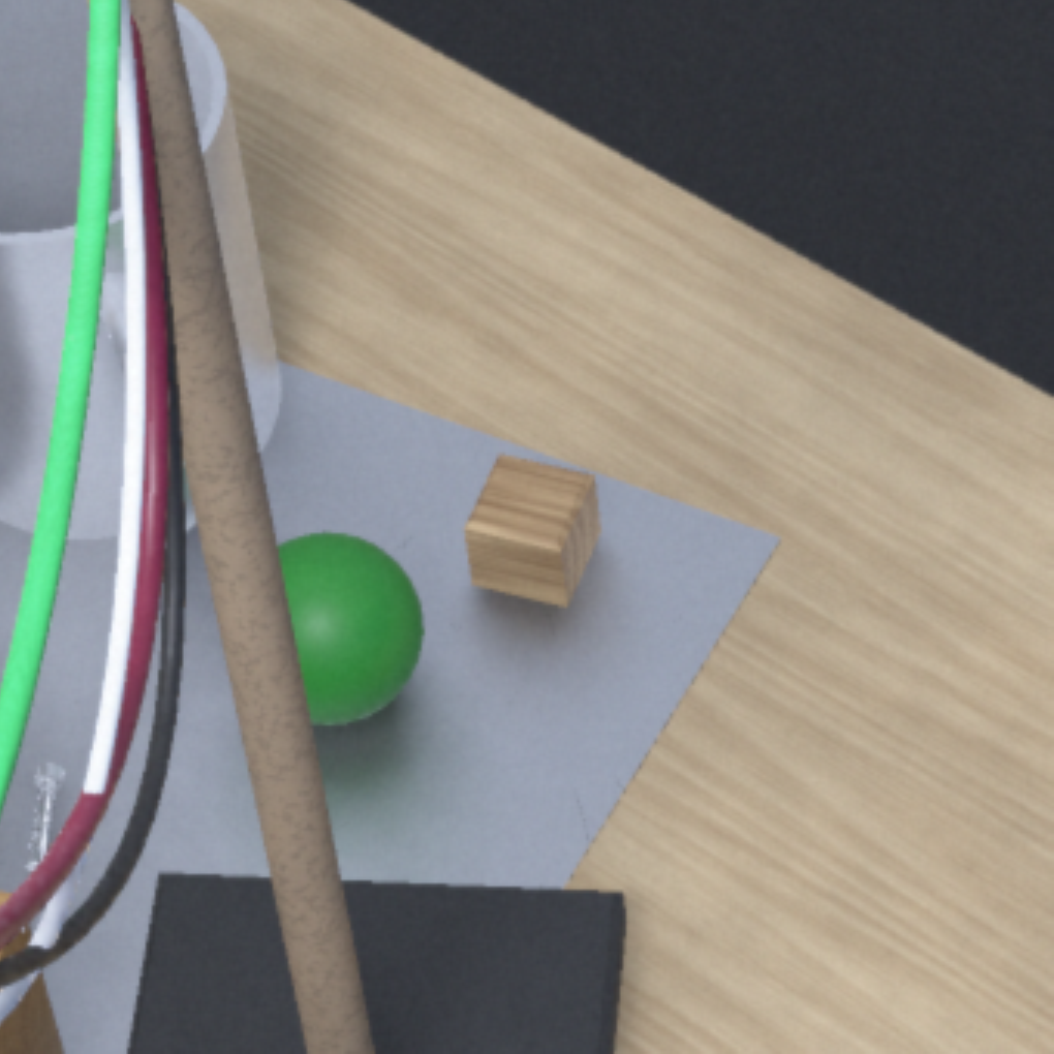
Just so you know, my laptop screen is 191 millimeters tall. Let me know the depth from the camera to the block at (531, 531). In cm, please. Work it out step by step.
Physical size ~ 2.9 cm
Opposite edges: (471, 515), (592, 543)
Size in pixels = sqrt((592 - 471)**2 + (543 - 515)**2) = 124 px
Focal length ~ 4780 px
Distance from the camera = focal length * physical size / size in pixels = 4780 * 2.9 / 124 = 111.8 cm
